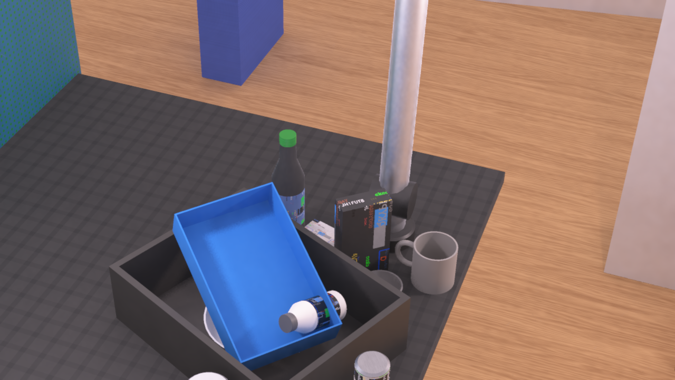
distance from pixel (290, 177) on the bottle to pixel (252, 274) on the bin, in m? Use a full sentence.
Taking depth into account, pixel (290, 177) on the bottle and pixel (252, 274) on the bin are 0.2 m apart.

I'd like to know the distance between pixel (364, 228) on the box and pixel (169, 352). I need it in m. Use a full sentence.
The 3D distance between pixel (364, 228) on the box and pixel (169, 352) comes to 0.4 m.

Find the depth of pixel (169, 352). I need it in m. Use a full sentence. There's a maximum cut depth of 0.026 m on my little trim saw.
The distance between the lens and pixel (169, 352) is 1.8 m.

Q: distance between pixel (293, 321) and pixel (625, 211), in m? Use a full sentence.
The direct distance between pixel (293, 321) and pixel (625, 211) works out to 1.7 m.

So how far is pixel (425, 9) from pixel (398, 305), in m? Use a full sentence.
The Euclidean distance from pixel (425, 9) to pixel (398, 305) measures 0.5 m.

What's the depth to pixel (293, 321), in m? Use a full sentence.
The range from the camera to pixel (293, 321) is 1.7 m.

